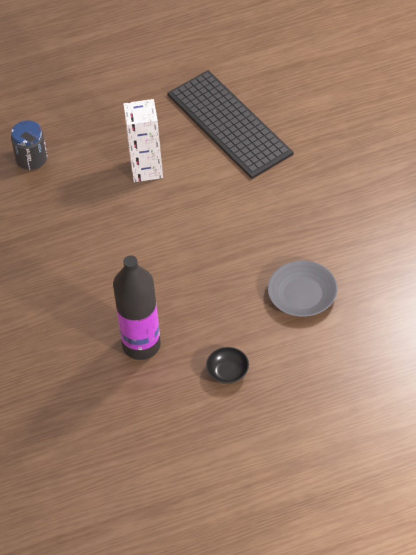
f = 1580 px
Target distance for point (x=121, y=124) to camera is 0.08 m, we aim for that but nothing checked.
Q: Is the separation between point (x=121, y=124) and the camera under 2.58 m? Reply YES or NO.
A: NO
